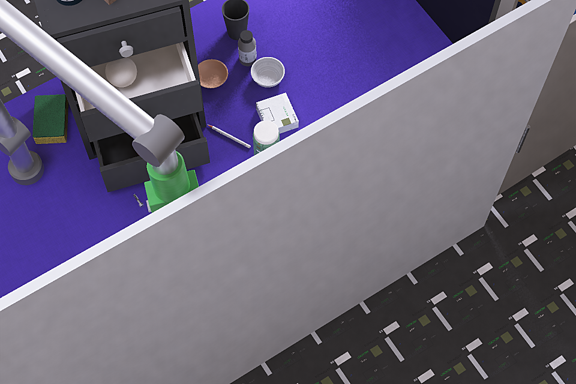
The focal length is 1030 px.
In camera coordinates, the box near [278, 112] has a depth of 2.5 m.
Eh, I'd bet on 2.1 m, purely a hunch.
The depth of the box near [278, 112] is 2.5 m.
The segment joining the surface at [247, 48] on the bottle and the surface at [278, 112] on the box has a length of 0.2 m.
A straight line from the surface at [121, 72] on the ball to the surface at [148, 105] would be 0.1 m long.
